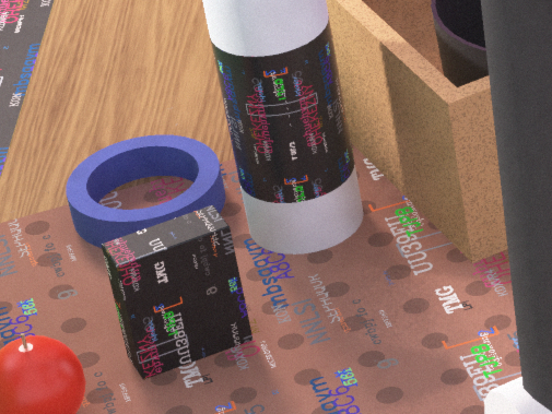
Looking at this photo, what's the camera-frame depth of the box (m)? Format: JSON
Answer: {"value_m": 2}
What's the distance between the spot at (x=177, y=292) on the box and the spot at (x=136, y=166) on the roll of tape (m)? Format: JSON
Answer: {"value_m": 0.2}
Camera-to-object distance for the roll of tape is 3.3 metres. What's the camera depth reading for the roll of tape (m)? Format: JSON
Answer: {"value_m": 3.3}
